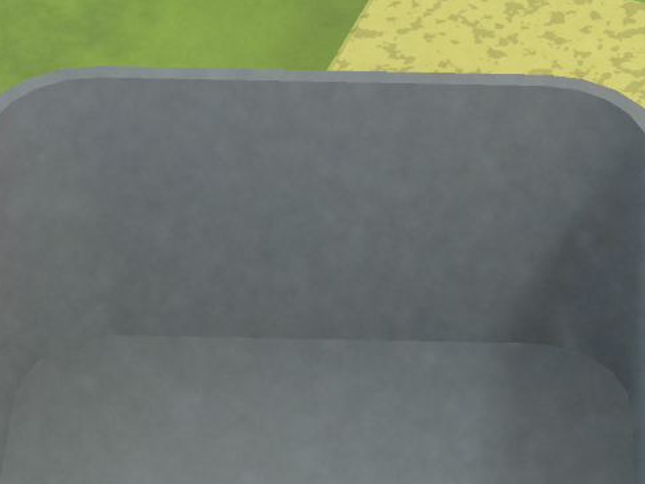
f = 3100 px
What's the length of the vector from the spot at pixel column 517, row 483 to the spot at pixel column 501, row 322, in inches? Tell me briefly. 1.7 inches or so.
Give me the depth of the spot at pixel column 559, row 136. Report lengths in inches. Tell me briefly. About 26 inches.
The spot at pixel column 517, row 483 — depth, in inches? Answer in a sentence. The spot at pixel column 517, row 483 sits about 26.4 inches away.
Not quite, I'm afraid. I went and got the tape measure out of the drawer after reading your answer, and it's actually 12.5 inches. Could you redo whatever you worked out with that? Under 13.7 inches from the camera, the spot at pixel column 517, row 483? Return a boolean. true
